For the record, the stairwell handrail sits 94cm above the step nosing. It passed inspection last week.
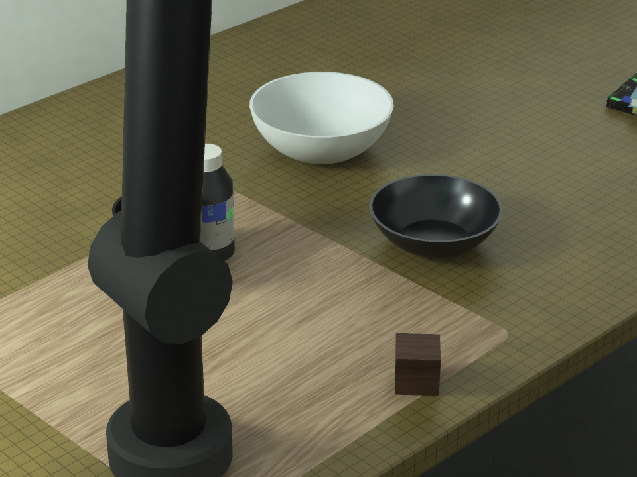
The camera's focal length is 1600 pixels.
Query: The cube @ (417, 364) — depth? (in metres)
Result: ~1.306 metres
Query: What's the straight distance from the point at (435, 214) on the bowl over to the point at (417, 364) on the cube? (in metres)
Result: ~0.279 metres
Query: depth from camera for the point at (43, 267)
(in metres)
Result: ~1.485 metres
